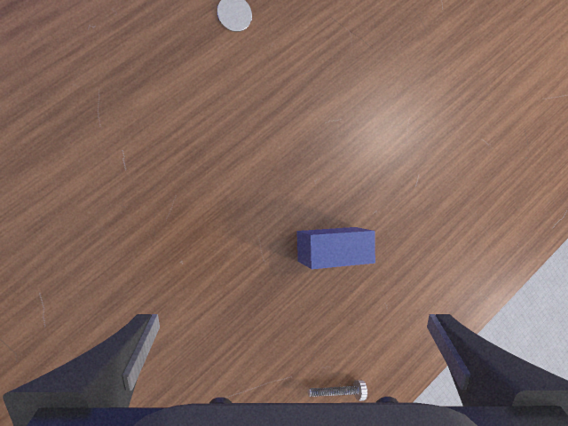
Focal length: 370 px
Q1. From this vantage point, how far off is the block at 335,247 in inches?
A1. 9.7 inches

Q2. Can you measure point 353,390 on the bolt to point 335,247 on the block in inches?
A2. 4.5 inches

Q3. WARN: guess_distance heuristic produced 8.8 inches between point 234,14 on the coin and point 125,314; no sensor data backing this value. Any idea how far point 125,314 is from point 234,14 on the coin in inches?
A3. 8.2 inches

